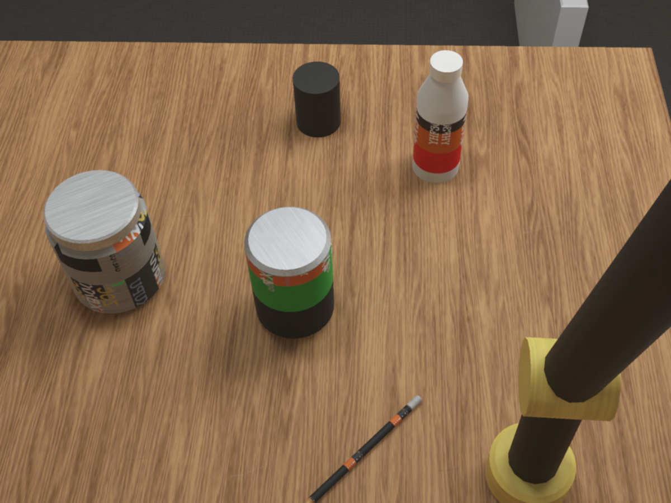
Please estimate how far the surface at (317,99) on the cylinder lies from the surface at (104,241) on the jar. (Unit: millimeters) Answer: 287
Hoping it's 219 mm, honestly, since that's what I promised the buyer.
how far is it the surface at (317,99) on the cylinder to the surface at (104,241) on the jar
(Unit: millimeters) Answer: 287
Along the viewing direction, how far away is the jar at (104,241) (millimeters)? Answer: 724
